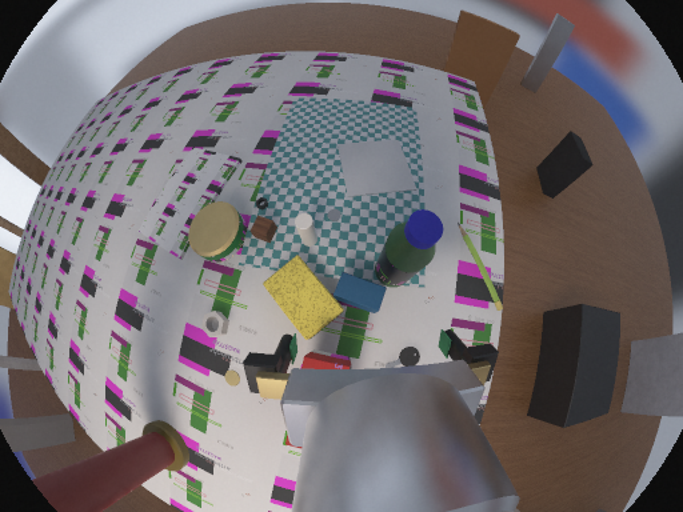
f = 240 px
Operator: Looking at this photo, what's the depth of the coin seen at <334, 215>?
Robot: ~333 mm.
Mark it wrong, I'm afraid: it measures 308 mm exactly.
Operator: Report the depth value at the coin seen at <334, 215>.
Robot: 308 mm.
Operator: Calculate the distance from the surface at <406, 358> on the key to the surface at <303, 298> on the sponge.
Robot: ~137 mm.
